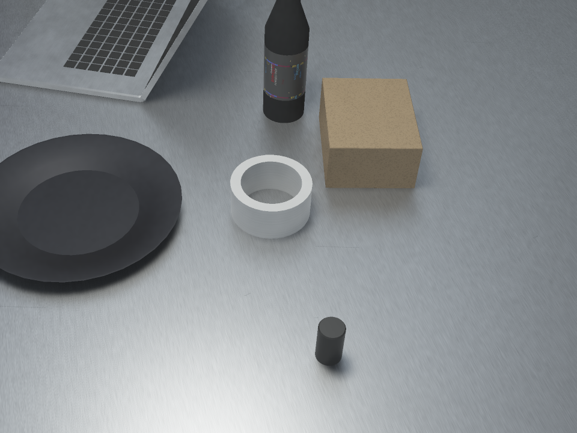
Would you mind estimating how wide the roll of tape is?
My estimate is 0.097 meters.

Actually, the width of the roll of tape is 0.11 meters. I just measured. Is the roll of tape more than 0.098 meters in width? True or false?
true

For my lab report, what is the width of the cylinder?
0.032 meters wide.

